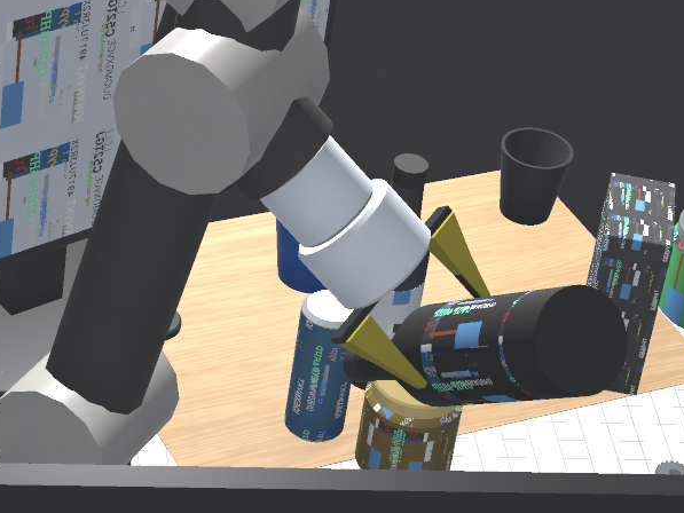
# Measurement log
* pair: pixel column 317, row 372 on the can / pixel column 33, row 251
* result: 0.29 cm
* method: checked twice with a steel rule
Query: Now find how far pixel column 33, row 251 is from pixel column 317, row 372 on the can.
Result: About 0.29 m, going by the photo. Is 0.29 cm a typo?
